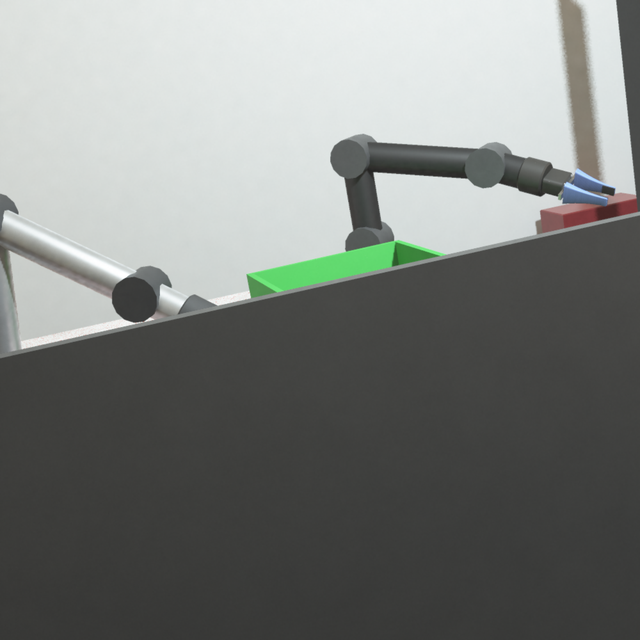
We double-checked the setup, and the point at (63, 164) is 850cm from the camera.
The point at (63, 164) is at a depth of 850cm.
